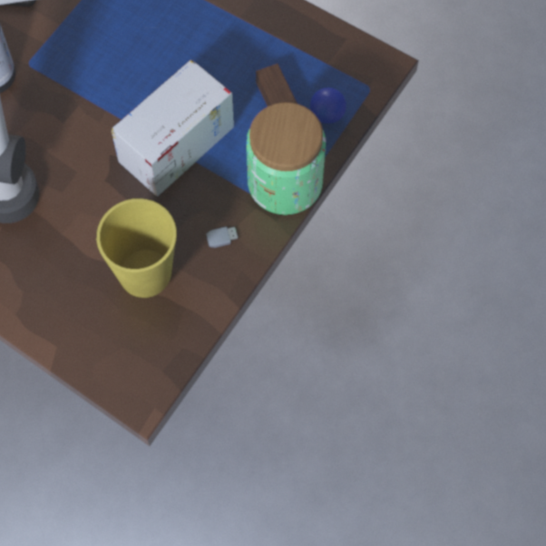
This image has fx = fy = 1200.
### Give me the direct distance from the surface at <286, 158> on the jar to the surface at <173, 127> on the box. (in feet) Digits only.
0.5

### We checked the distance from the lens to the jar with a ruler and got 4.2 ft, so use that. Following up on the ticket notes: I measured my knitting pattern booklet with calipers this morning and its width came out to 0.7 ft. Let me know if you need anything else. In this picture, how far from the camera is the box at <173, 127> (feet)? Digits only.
4.4

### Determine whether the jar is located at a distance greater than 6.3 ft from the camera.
No

